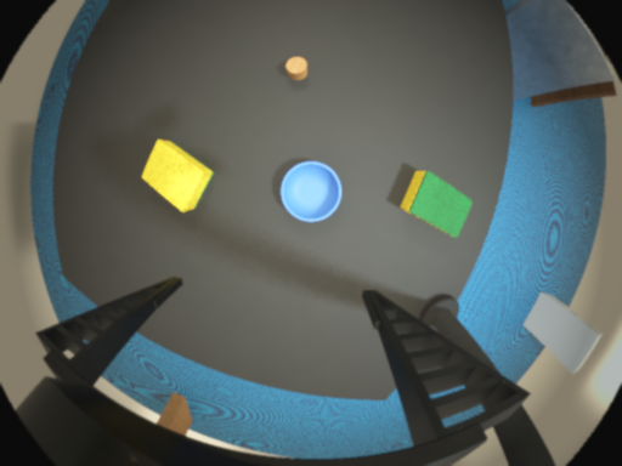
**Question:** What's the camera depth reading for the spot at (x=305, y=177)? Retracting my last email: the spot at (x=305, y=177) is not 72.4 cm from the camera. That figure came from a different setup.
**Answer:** 30.6 cm

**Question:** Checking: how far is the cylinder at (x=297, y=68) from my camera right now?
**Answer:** 24.3 cm

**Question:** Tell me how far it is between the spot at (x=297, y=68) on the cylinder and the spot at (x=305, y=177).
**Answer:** 16.7 cm

